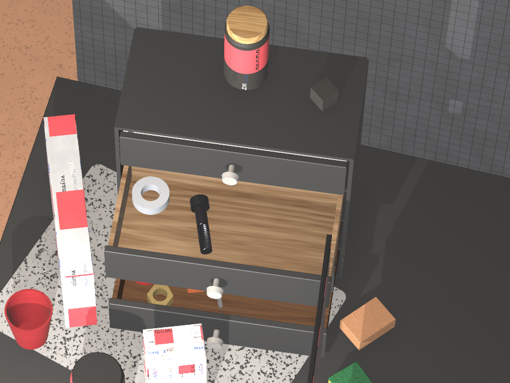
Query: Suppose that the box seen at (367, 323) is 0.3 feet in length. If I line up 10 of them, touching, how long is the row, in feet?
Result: That comes to 3 feet.
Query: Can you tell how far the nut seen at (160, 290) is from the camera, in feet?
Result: 16.7 feet from the camera.
